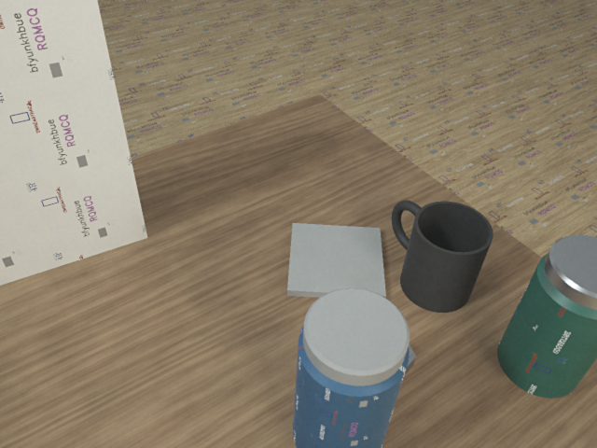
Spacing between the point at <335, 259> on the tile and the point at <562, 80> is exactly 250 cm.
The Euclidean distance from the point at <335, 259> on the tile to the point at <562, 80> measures 250 cm.
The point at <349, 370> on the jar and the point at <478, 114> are 229.1 cm apart.
